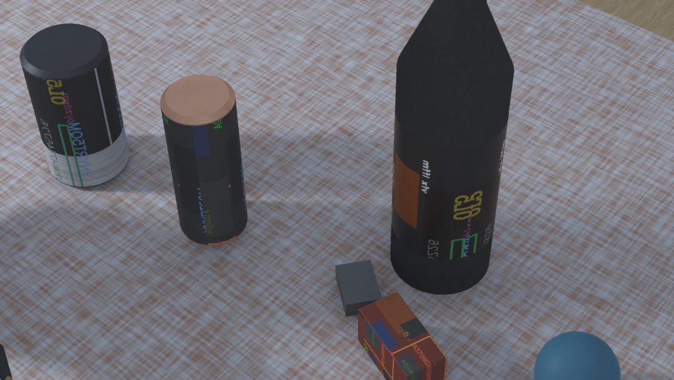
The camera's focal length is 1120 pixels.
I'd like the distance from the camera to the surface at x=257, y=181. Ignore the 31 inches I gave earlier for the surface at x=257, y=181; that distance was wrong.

36.2 inches

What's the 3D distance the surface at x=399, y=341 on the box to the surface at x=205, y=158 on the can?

7.4 inches

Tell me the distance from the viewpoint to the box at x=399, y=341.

29.8 inches

